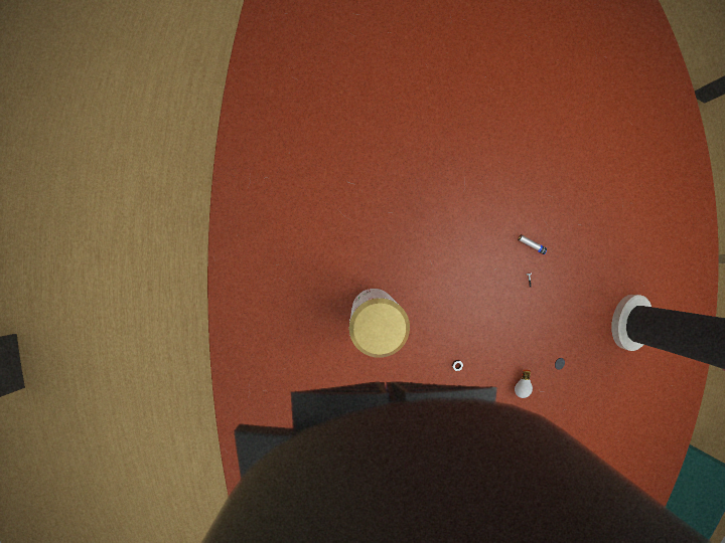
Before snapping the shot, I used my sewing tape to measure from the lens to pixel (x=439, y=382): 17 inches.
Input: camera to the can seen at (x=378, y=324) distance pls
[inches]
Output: 12 inches
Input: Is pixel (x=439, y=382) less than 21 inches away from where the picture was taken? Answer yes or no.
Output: yes
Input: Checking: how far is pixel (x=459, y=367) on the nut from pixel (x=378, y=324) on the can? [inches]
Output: 8 inches
